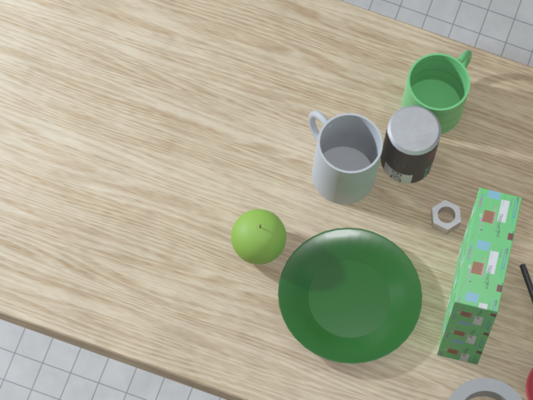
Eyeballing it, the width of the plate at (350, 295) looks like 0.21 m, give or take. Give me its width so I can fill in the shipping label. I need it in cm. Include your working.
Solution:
Distance ≈ 379.4 cm
Endpoints: (280, 277), (419, 314)
Size in the image = sqrt((419 - 280)^2 + (314 - 277)^2) = 144 px
Focal length ≈ 2780 px
Real size = distance * size in the image / focal length = 379.4 * 144 / 2780 = 19.7 cm
